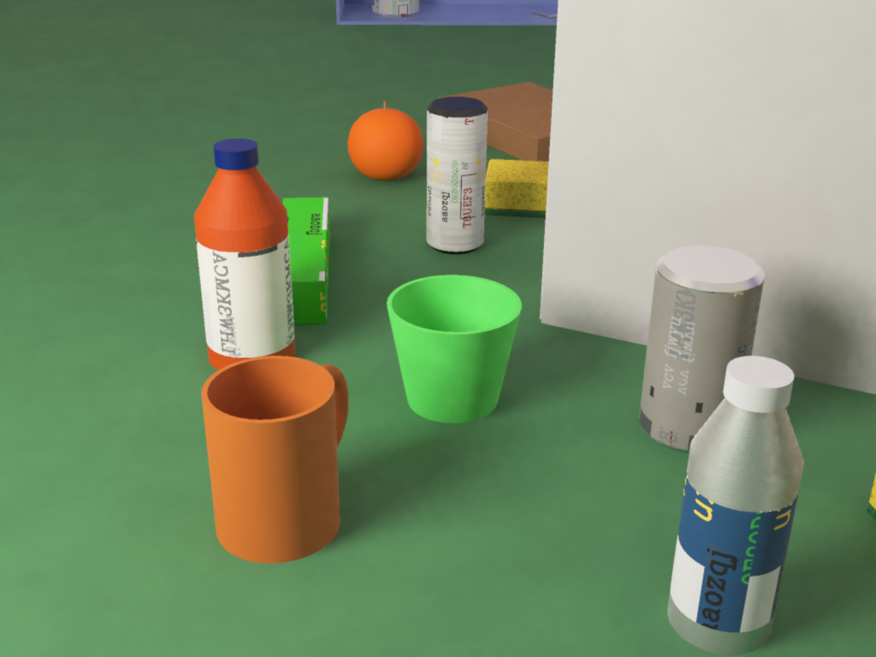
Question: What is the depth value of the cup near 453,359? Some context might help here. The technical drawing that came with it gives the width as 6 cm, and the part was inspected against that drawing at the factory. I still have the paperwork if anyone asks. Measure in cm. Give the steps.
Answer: Physical span = 6.0 cm, as given
Endpoints: (393, 333), (508, 361)
Span in the image = √((508 - 393)² + (361 - 333)²) = 118 px
Focal length ≈ 1080 px
Distance = focal length × physical span / span in the image = 1080 × 6.0 / 118 = 54.9 cm
